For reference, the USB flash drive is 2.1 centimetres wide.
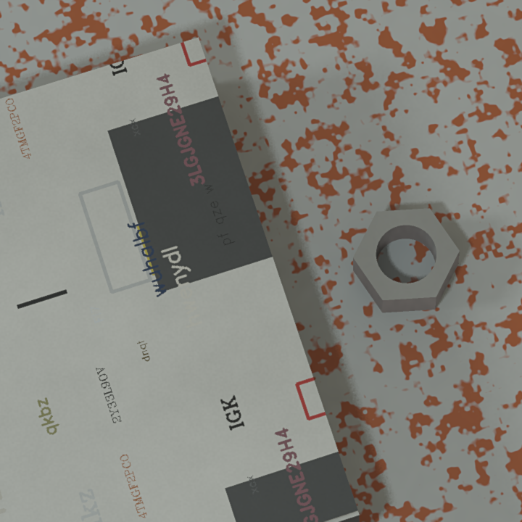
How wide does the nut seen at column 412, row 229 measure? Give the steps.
Depth ≈ 102.5 cm
Edge pixels: (353, 263), (458, 257)
Apparent size = √((458 − 353)² + (263 − 257)²) = 105 px
Focal length ≈ 3700 px
Real size = depth × apparent size / focal length = 102.5 × 105 / 3700 = 2.9 cm
